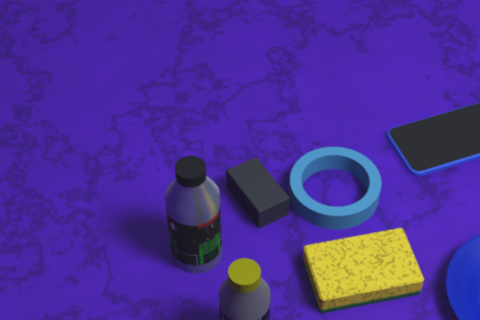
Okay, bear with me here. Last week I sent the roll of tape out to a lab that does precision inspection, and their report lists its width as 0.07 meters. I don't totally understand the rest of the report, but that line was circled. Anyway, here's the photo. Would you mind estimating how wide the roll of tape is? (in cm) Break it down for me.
Real size = 7.0 cm (given)
So the width is 7.0 cm.
